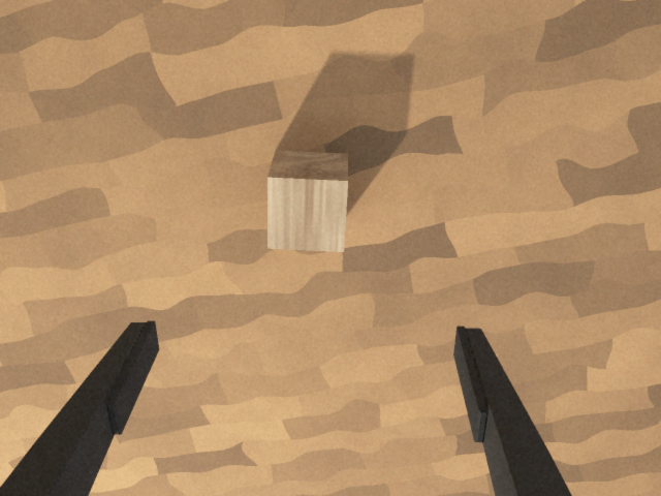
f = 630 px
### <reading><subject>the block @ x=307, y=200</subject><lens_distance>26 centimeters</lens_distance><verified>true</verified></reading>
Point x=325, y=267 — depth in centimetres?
31.3

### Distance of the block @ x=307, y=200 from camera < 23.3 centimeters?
No.

